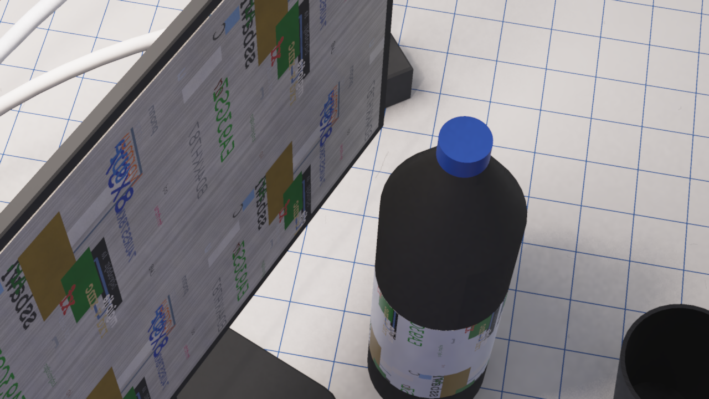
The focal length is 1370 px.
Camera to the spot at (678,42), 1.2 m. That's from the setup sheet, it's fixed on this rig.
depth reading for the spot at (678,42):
1.2 m.
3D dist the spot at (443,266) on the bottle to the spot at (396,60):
0.35 m.
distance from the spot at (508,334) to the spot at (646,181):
0.18 m.
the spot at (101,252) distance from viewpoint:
0.69 m.
